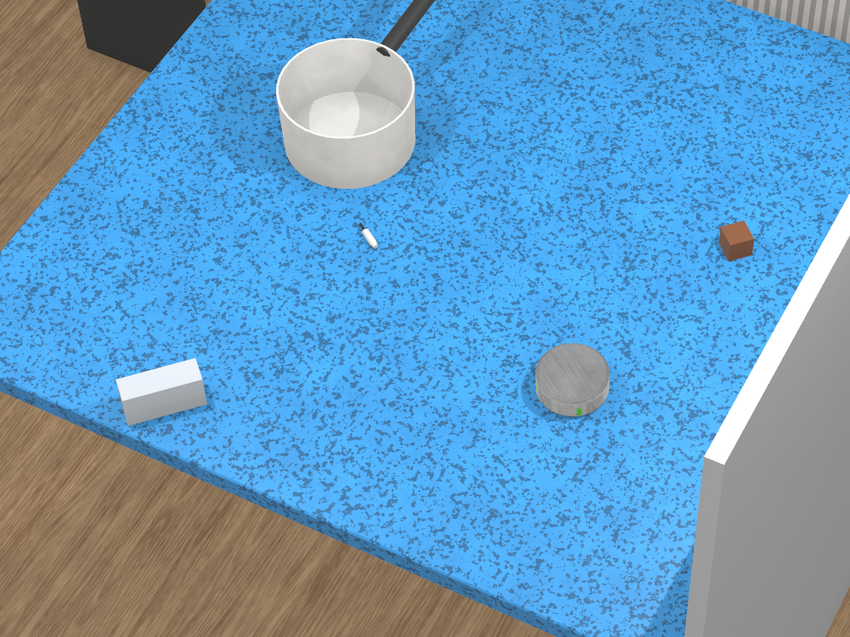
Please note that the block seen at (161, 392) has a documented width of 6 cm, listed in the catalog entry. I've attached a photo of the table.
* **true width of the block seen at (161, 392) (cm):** 6
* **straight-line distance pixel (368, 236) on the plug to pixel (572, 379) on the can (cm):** 37
